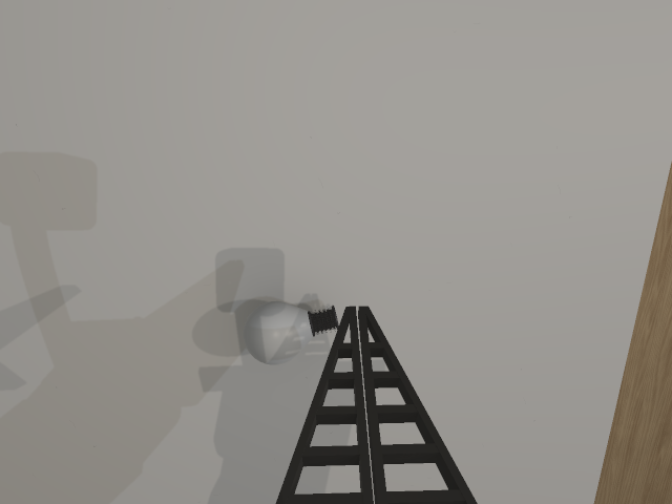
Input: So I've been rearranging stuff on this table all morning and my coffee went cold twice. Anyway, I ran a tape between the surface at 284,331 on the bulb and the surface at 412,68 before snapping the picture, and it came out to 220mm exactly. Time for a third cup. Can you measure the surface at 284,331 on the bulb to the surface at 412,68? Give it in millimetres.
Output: 220mm
